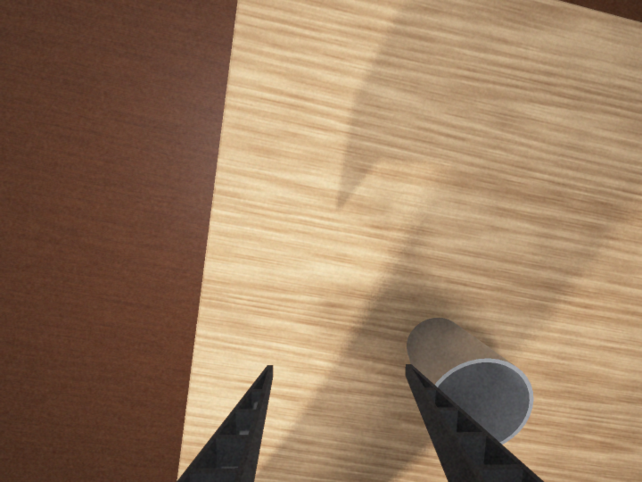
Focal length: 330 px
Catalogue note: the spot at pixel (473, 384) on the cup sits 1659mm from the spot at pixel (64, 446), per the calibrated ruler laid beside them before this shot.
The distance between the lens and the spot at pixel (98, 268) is 1127mm.
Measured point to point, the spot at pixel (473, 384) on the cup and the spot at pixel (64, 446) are 1659mm apart.
